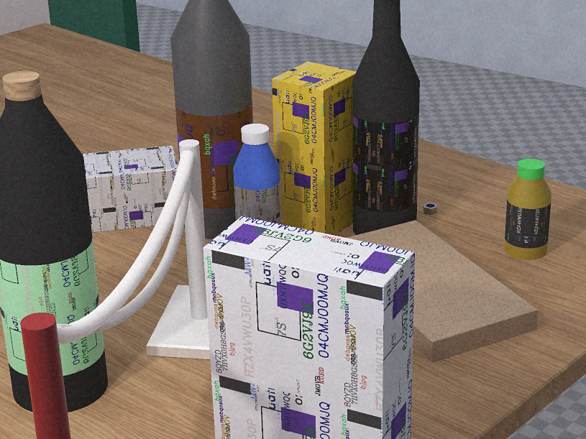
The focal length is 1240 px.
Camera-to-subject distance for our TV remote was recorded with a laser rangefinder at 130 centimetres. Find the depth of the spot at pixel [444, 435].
around 110.7 centimetres

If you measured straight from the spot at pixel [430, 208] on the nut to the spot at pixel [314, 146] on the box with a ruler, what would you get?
around 18.7 centimetres

